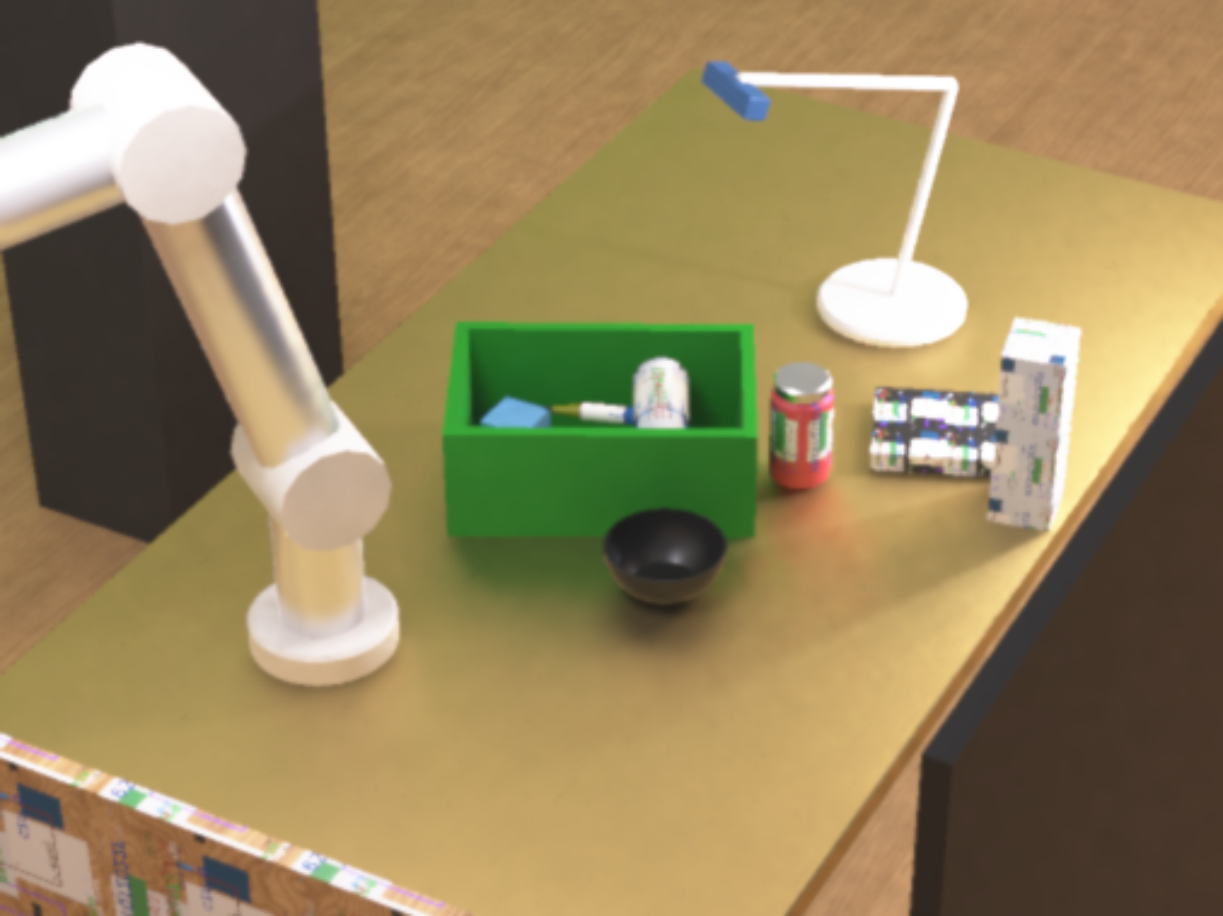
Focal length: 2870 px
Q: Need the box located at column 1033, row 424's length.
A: Around 0.21 meters.
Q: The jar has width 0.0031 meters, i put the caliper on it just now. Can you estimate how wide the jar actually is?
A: Roughly 0.06 meters. The 0.0031 meters figure must have the wrong number or unit.
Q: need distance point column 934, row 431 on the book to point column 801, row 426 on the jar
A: Around 0.17 meters.
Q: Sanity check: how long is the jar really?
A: Around 0.13 meters.
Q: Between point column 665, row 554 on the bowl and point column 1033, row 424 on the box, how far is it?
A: Around 0.37 meters.
